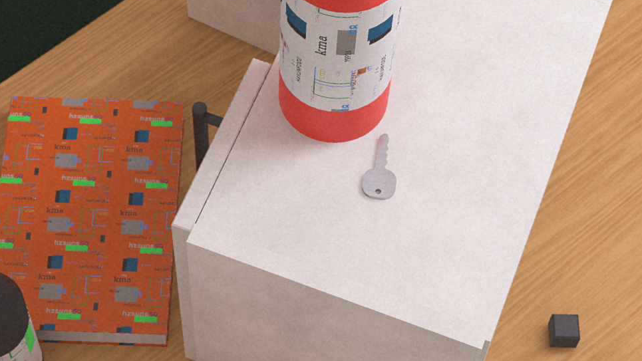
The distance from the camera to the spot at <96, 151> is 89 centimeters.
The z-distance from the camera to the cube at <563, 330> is 85 centimeters.
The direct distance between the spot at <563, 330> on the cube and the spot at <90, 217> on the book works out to 28 centimeters.
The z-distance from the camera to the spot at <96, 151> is 89 centimeters.
